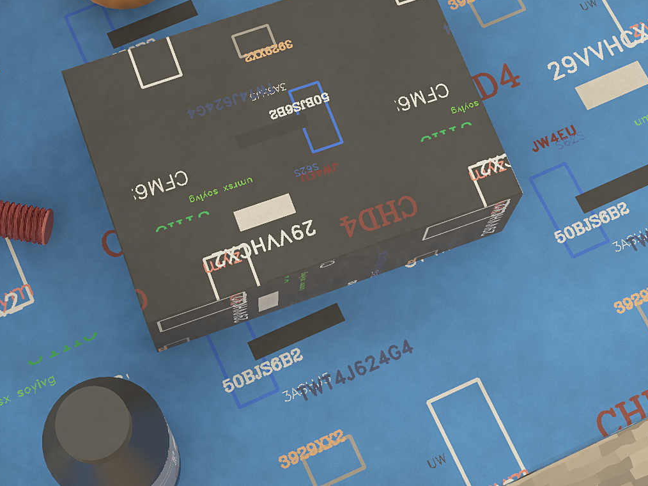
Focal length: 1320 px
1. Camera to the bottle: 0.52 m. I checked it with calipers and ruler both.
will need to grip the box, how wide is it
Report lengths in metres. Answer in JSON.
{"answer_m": 0.189}
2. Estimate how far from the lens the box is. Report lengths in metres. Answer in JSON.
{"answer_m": 0.639}
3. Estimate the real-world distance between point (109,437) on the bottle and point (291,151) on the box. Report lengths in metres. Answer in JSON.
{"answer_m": 0.181}
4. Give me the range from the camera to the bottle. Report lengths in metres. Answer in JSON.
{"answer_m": 0.52}
